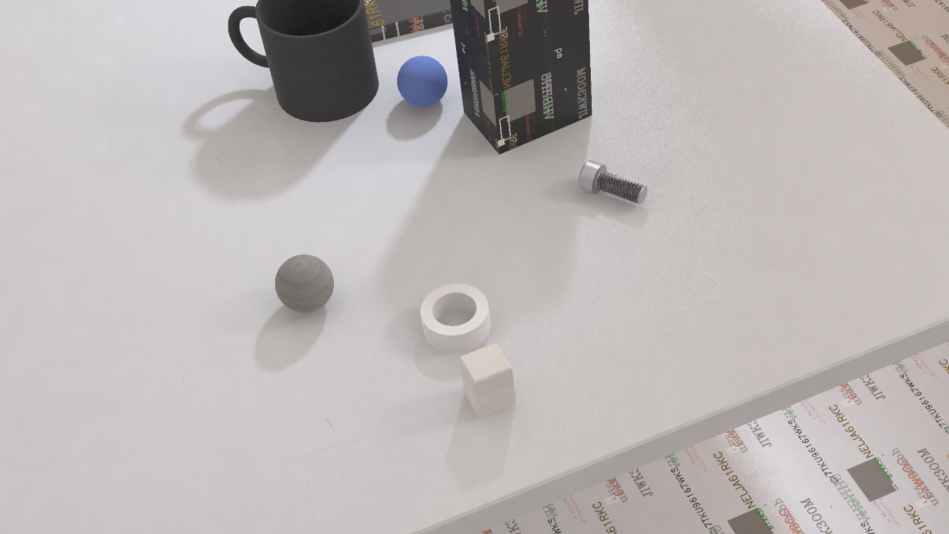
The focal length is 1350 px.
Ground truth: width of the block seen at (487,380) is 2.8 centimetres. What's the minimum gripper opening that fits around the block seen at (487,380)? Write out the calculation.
Actual size ≈ 2.8 cm (from the question)
So the width is 2.8 cm.
